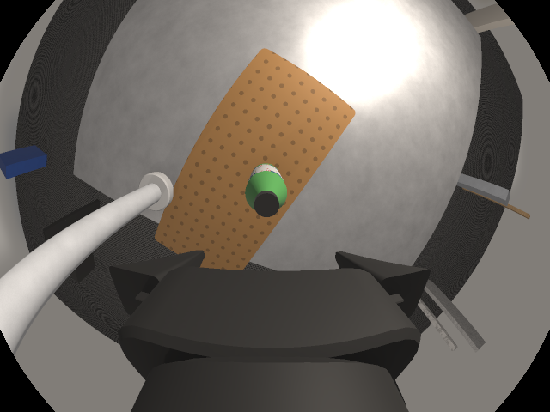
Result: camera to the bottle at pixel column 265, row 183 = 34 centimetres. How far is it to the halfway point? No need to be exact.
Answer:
It works out to 17 centimetres.
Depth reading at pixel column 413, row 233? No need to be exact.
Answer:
The camera is 65 centimetres from pixel column 413, row 233.
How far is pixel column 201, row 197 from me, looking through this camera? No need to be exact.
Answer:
The depth is 54 centimetres.
